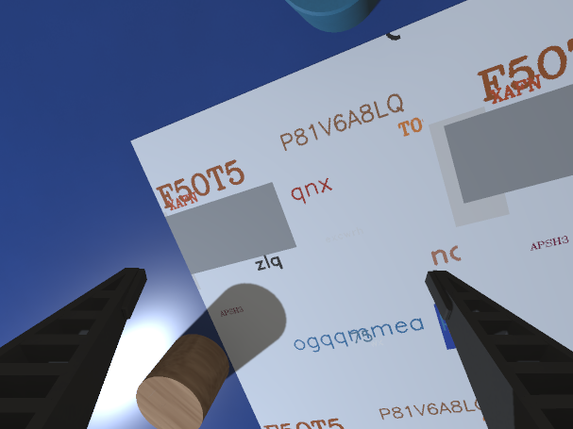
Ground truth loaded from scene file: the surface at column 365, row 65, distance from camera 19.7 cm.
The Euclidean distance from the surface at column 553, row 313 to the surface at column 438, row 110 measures 13.6 cm.
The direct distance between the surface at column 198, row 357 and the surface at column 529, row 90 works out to 25.6 cm.
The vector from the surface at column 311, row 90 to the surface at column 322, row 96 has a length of 0.7 cm.
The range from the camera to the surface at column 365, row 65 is 19.7 cm.
